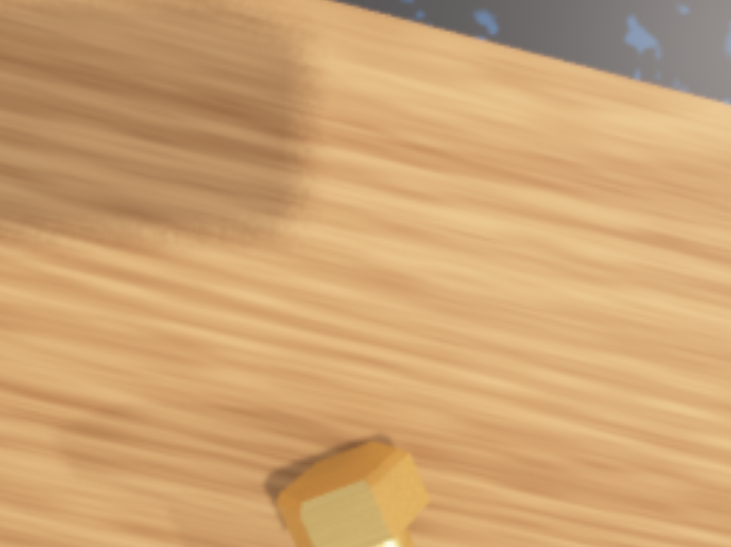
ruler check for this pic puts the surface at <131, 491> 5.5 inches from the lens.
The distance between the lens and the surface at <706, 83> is 4.9 inches.
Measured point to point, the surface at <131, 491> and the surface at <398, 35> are 2.7 inches apart.
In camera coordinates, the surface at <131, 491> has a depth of 5.5 inches.
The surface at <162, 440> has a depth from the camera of 5.4 inches.
